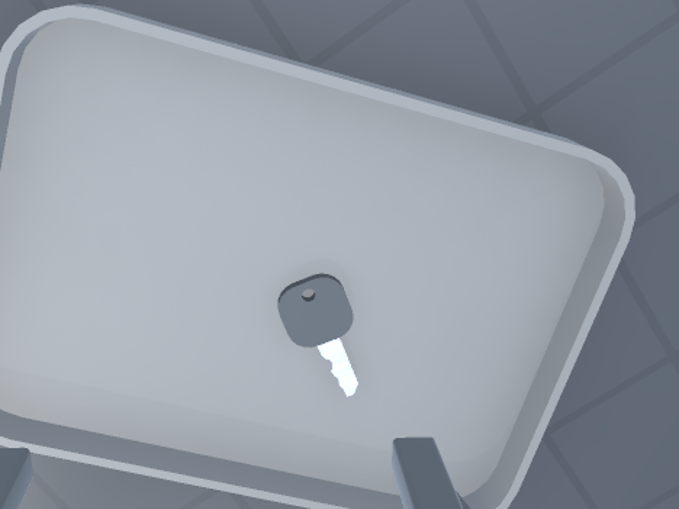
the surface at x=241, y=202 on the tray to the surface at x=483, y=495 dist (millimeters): 126
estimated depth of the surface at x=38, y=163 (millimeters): 218
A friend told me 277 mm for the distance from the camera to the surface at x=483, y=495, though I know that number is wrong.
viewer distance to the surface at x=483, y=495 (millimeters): 268
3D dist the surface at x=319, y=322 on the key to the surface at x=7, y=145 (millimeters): 102
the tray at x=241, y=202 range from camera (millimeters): 229
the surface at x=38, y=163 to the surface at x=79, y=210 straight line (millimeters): 17
